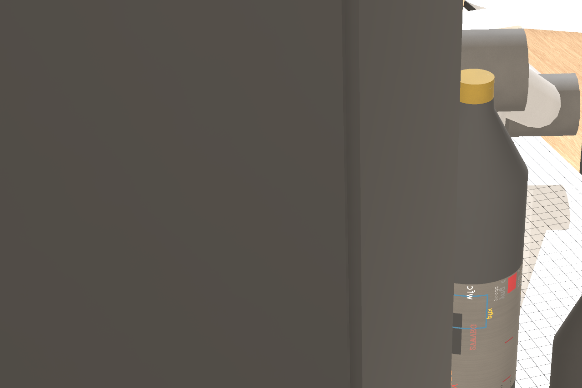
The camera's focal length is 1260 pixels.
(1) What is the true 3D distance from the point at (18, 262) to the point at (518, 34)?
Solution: That's roughly 469 mm.
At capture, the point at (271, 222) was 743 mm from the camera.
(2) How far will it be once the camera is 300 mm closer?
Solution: That would be 443 mm.
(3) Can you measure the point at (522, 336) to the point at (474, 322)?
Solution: It comes to 210 mm.
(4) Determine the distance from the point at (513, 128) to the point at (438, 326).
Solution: Straight line: 599 mm.
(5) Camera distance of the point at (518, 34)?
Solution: That's 1094 mm.
